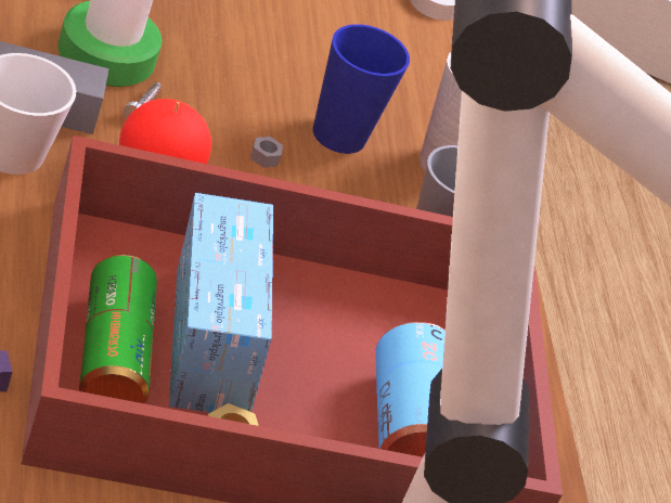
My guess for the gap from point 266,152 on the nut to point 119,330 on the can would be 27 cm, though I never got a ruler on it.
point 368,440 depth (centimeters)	177
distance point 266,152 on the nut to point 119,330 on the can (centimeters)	33
